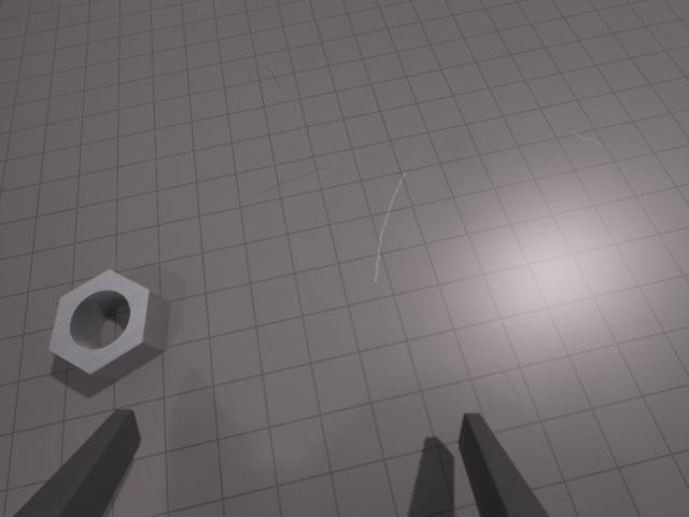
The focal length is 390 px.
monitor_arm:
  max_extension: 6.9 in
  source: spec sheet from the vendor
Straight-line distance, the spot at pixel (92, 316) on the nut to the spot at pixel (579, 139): 8.4 in.
